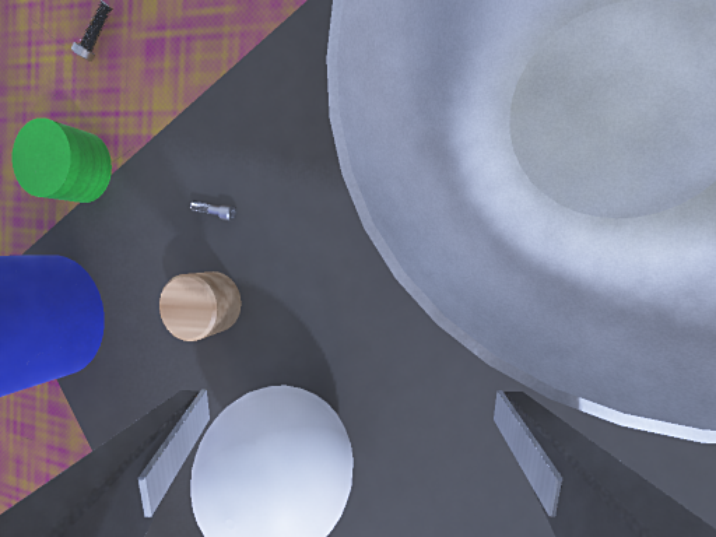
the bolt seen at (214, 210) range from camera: 16.7 centimeters.
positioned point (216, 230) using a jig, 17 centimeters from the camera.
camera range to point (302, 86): 15.6 centimeters.
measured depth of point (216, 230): 17 centimeters.
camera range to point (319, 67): 15.4 centimeters.
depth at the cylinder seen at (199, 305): 15 centimeters.
